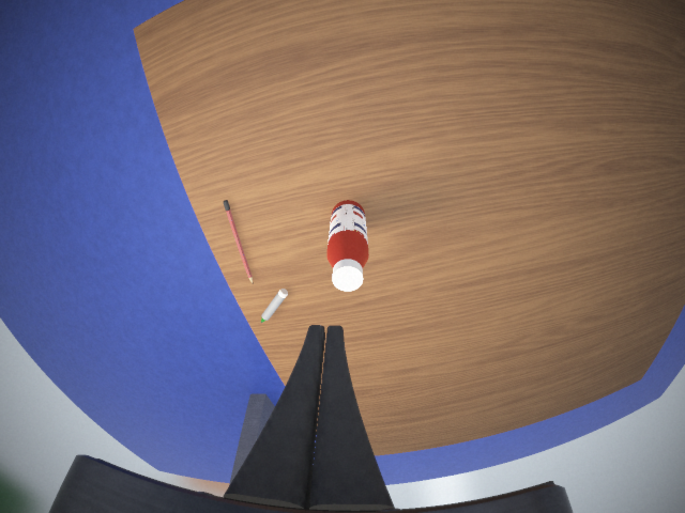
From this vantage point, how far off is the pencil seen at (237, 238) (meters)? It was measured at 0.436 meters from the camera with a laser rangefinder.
0.436
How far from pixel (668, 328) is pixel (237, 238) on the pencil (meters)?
1.194
